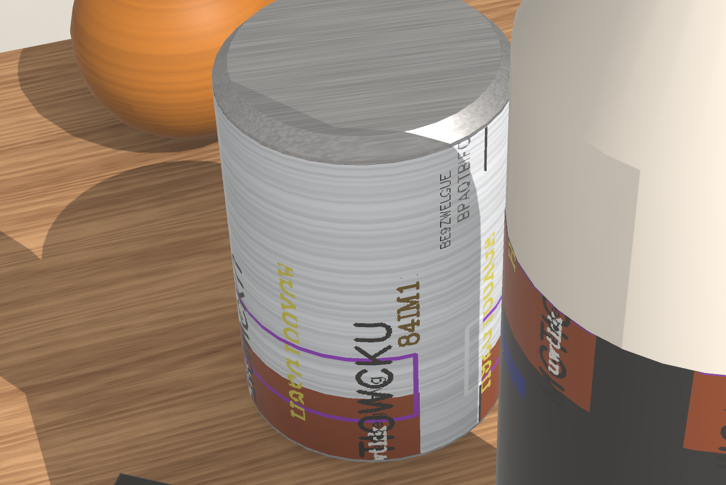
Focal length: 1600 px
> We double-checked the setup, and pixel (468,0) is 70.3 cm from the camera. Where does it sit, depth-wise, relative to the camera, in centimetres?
70.3 cm
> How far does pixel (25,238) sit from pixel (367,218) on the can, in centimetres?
20.3 cm
